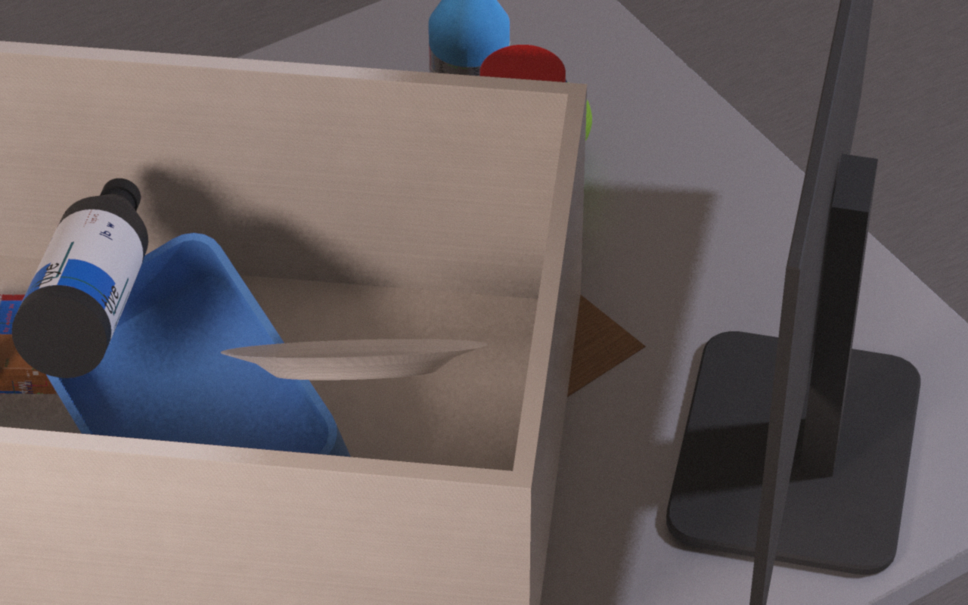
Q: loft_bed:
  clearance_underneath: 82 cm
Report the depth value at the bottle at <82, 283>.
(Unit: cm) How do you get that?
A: Actual span ≈ 6.6 cm
Opposite edges: (43, 257), (128, 296)
Apparent span = √((128 - 43)² + (296 - 257)²) = 94 px
Focal length ≈ 2620 px
Distance from the camera = focal length × actual span / apparent span = 2620 × 6.6 / 94 = 184.0 cm
